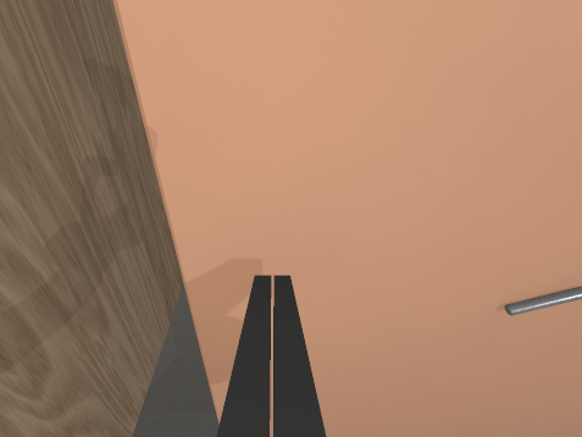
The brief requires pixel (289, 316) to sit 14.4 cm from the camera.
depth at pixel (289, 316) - 9.3 cm
